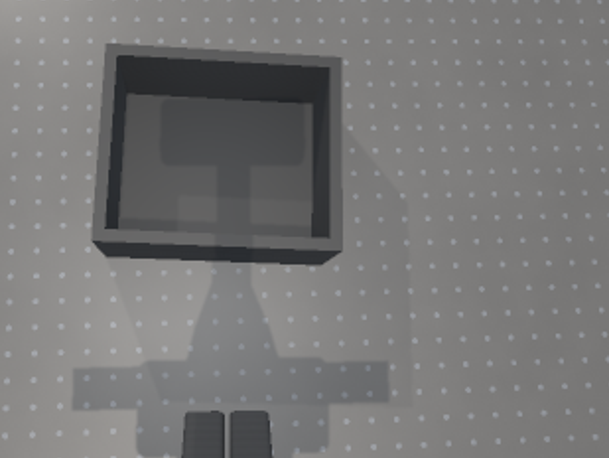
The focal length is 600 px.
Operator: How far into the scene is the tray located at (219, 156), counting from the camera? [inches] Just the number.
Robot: 12.1
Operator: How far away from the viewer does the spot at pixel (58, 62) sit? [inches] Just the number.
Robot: 12
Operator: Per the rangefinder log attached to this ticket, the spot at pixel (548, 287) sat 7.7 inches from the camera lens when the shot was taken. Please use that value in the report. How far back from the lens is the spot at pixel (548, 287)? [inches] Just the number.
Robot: 7.7
